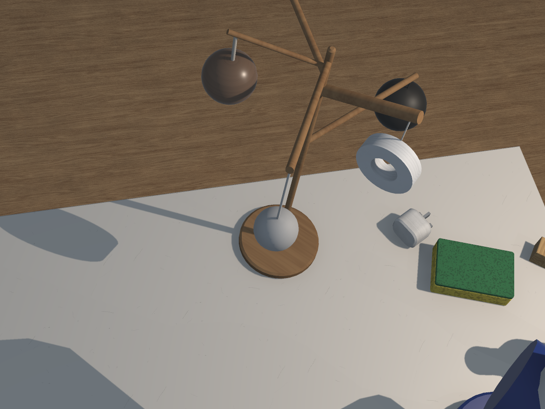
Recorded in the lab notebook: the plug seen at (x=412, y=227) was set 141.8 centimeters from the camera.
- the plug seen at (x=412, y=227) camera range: 141.8 centimeters
